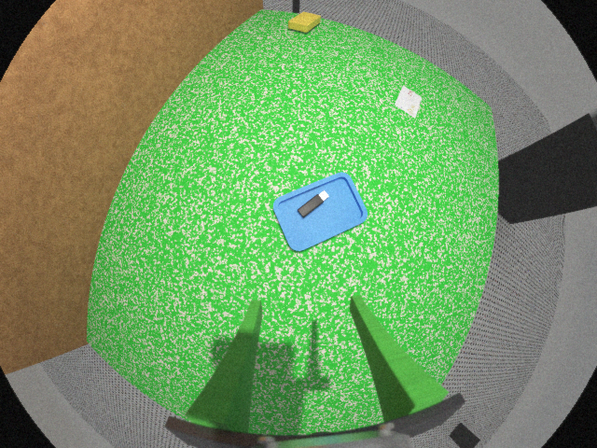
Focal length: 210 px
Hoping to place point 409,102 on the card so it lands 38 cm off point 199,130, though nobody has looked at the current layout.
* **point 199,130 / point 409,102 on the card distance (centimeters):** 45
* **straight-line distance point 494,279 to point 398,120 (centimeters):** 198.2
